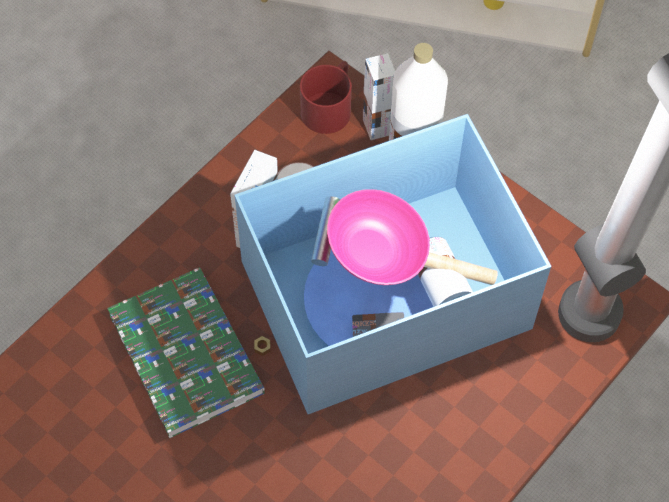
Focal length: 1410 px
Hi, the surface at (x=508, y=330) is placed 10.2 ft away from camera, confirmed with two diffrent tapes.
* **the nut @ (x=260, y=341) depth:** 10.3 ft.
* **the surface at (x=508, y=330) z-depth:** 10.2 ft.
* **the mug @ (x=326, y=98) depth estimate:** 11.3 ft.
